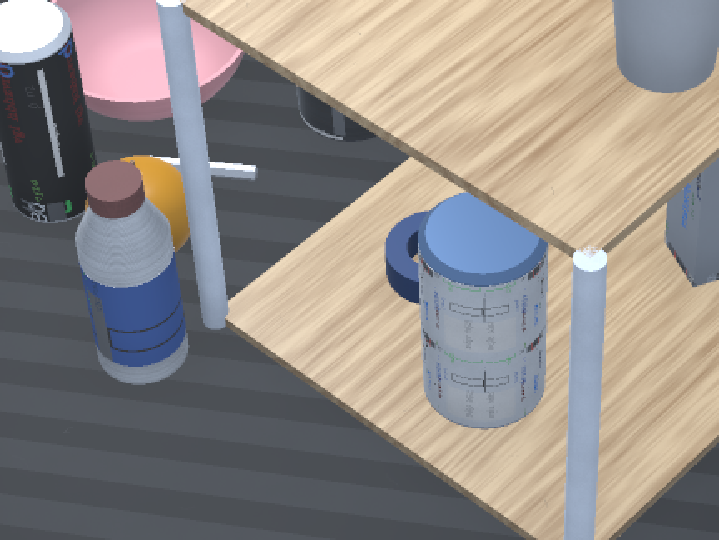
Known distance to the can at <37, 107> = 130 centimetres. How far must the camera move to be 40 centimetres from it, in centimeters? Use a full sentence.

It works out to 90 centimetres.

